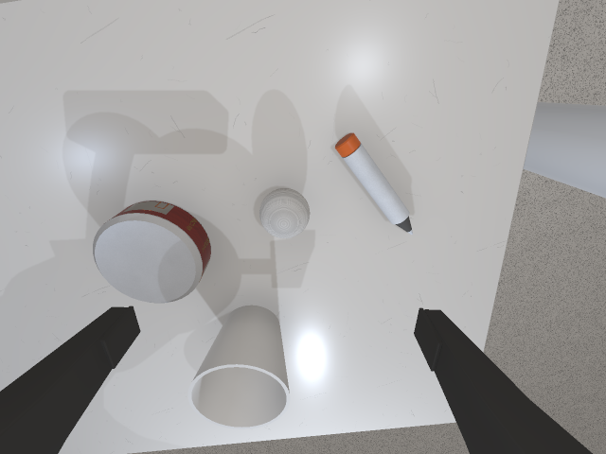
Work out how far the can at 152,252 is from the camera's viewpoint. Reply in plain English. Estimated at 221 millimetres.
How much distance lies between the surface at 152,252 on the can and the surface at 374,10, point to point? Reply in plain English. About 231 millimetres, straight-line.
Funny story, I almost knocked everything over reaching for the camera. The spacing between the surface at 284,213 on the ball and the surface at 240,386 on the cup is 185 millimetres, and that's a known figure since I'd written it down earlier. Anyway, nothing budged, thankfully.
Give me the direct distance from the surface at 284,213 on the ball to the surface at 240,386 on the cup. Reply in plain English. 185 millimetres
